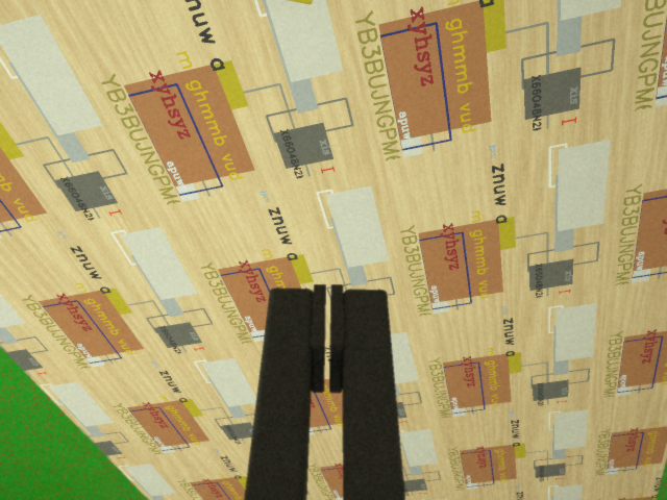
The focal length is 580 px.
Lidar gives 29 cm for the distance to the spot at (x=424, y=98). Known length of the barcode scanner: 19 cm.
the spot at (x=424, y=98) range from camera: 29 cm.
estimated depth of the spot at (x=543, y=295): 38 cm.
